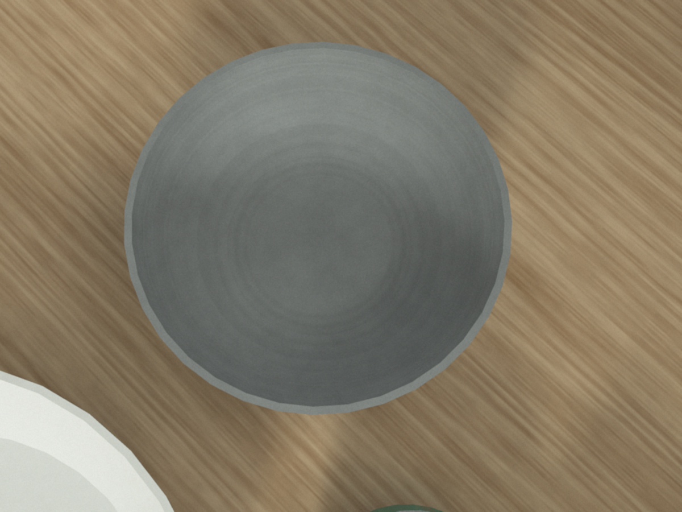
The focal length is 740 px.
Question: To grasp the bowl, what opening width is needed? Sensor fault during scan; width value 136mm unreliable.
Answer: 153mm

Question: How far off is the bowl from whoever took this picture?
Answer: 337mm

